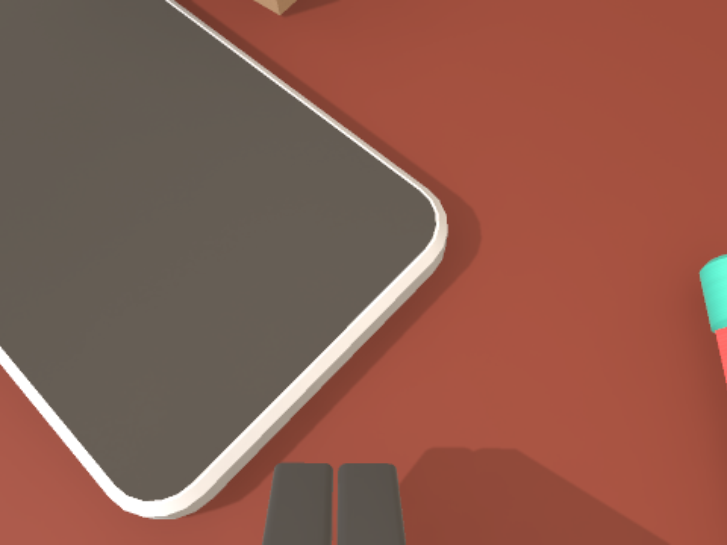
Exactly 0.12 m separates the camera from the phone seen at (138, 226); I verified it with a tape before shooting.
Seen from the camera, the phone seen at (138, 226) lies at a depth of 0.12 m.
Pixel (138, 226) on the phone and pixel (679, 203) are 0.103 m apart.
